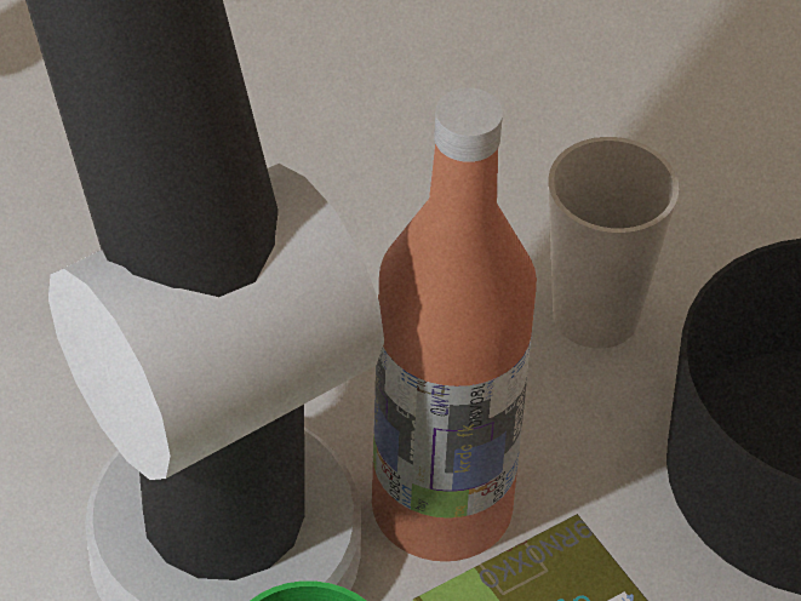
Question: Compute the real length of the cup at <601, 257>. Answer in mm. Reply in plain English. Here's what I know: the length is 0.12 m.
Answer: The answer is 120 mm.

